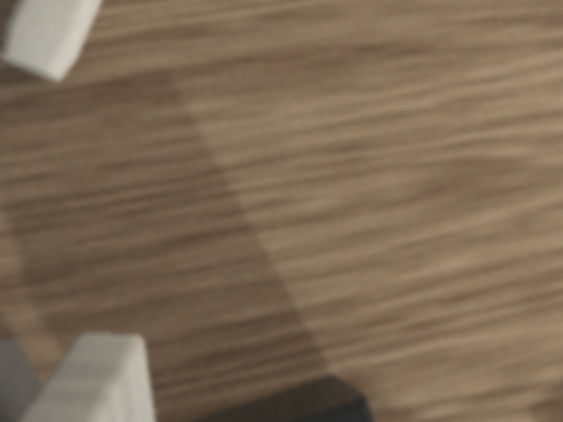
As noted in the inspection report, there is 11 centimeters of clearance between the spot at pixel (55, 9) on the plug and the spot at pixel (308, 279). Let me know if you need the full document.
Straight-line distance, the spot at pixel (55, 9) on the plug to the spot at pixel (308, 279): 11 centimeters.
